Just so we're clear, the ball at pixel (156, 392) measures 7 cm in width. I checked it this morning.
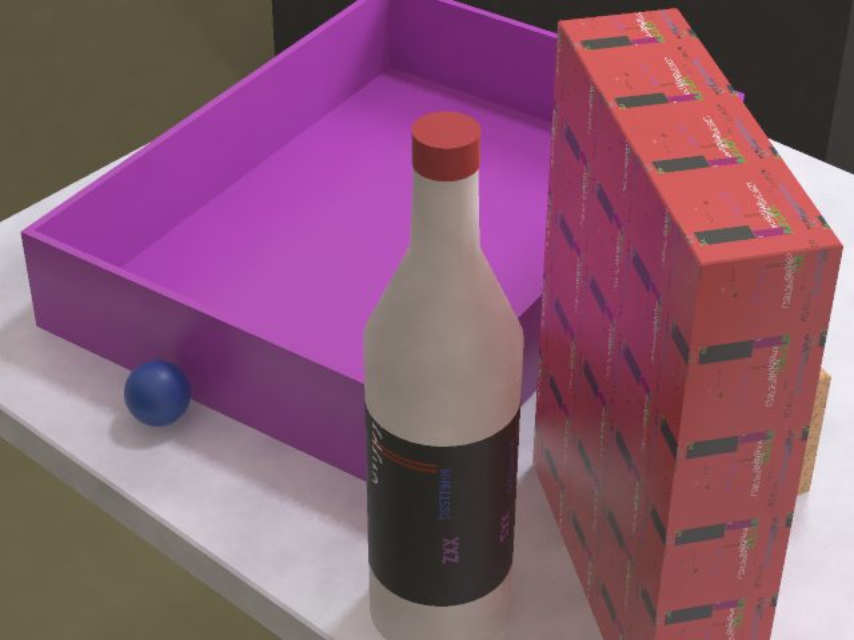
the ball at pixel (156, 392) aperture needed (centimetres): 7
